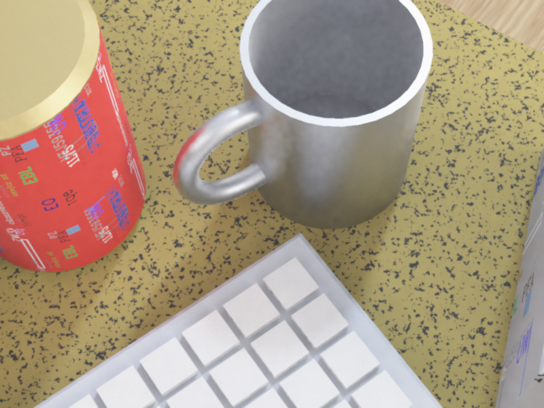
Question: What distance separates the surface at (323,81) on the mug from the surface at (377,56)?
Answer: Straight line: 3.5 centimetres.

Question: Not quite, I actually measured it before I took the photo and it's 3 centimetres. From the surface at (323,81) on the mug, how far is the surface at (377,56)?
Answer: From what you told me, 3 centimetres.

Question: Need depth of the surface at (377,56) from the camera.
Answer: 31.3 centimetres from the camera.

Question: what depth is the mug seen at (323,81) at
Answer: 33.6 centimetres from the camera.

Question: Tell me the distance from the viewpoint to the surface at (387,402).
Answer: It's 27.6 centimetres away.

